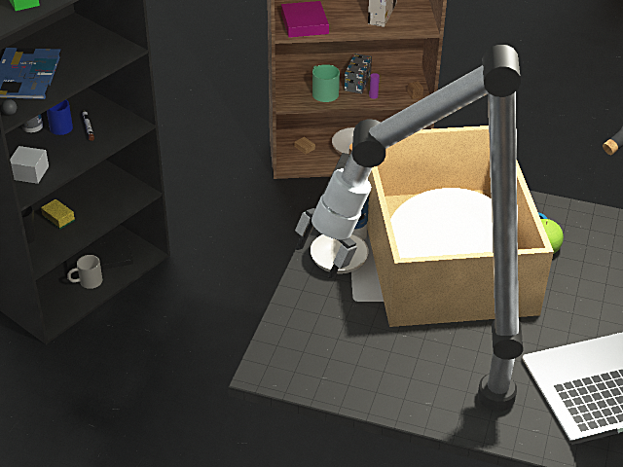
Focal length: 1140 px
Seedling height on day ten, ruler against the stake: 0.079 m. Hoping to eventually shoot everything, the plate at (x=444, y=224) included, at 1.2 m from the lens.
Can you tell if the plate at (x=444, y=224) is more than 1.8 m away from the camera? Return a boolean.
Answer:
True
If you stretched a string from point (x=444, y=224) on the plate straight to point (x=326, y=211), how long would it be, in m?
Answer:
Approximately 0.6 m
